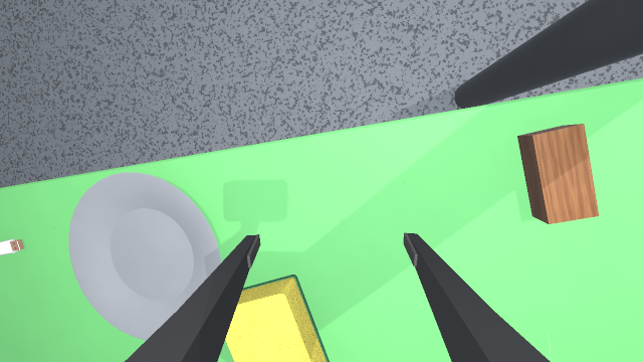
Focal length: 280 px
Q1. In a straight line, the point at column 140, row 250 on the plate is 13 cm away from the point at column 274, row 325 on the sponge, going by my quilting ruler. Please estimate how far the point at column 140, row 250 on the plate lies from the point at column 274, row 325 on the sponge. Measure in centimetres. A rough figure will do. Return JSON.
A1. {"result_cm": 13}

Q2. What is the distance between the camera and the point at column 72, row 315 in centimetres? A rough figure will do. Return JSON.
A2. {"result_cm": 26}

